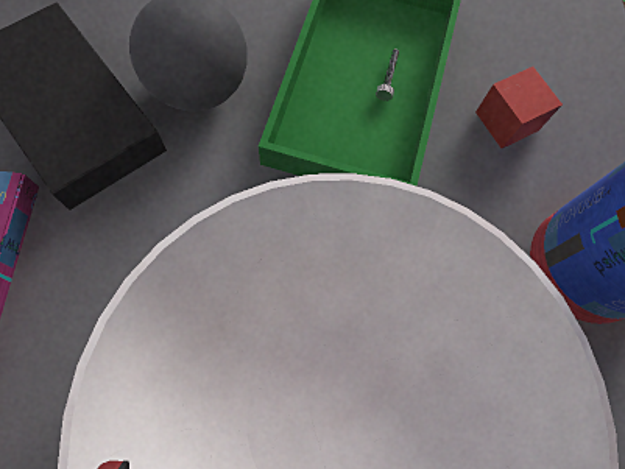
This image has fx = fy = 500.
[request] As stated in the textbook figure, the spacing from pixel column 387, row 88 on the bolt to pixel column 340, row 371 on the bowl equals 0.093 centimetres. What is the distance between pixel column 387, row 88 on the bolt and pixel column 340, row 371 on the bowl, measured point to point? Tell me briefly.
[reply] Roughly 15 centimetres. The 0.093 centimetres figure must have the wrong number or unit.
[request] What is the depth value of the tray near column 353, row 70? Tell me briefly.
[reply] 28.2 centimetres from the camera.
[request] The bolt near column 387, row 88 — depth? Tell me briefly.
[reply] That's 26.8 centimetres.
